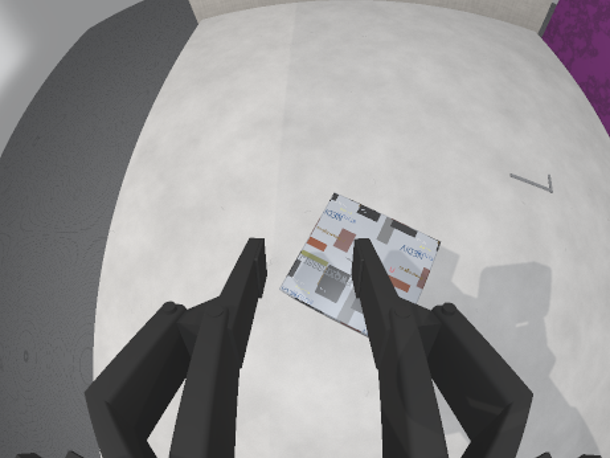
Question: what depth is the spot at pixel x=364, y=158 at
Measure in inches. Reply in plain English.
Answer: Roughly 9.8 inches.

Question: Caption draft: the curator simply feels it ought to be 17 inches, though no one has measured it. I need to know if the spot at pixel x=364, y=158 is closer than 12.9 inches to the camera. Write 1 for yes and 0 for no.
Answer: 1

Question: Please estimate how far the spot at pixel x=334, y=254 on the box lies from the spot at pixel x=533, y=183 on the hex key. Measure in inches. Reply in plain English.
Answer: Around 9.7 inches.

